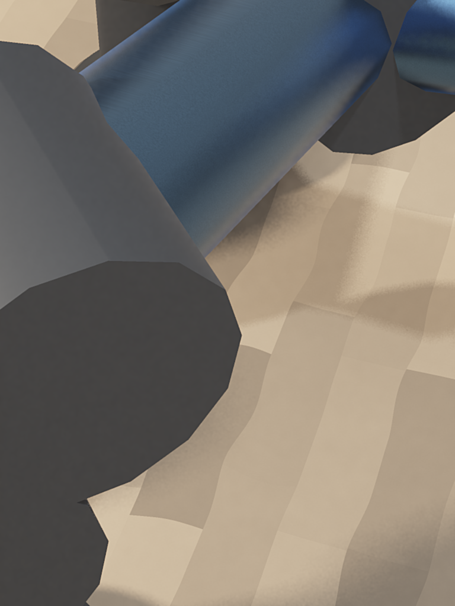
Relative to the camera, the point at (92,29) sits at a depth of 1006 mm.
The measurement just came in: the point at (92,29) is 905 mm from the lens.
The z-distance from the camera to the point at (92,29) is 905 mm.
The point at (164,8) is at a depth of 726 mm.
